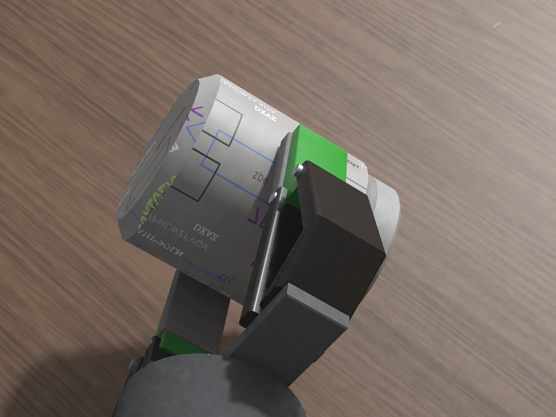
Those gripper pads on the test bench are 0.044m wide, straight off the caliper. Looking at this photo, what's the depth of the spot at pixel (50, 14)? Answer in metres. 0.613m
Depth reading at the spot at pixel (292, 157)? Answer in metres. 0.394m
